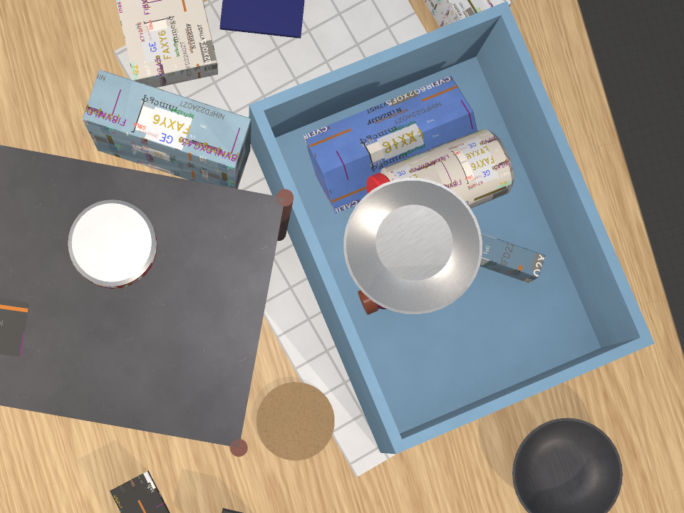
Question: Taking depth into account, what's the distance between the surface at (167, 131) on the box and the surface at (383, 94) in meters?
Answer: 0.33 m

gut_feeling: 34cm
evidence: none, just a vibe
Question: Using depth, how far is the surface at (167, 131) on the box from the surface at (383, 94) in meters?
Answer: 0.33 m

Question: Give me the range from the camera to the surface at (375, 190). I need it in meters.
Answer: 2.01 m

